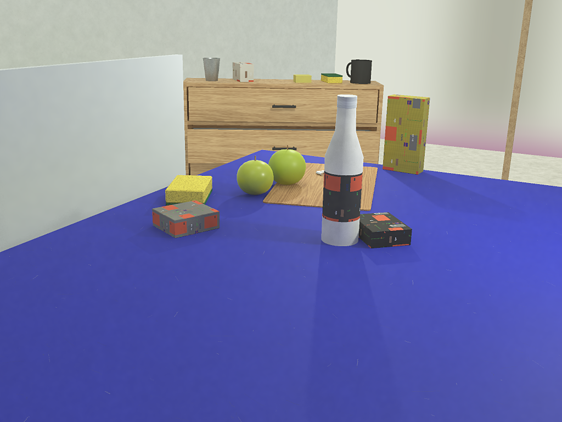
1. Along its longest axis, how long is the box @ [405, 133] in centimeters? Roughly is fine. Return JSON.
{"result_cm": 17}
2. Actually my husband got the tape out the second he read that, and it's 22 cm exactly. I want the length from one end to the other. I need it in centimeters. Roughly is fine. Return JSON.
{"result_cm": 22}
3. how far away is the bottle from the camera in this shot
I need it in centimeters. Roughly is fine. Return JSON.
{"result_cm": 118}
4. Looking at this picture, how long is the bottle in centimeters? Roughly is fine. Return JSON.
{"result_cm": 30}
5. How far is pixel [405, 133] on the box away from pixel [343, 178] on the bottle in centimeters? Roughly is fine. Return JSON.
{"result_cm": 66}
